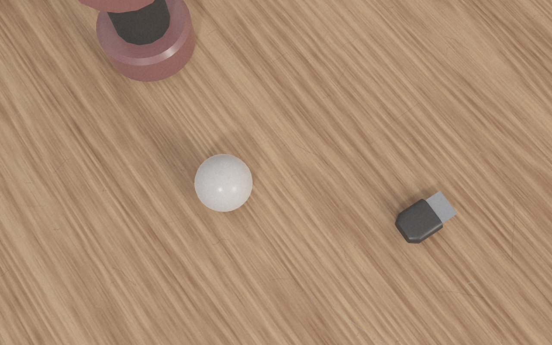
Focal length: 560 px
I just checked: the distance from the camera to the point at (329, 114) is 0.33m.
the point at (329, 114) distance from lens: 0.33m.
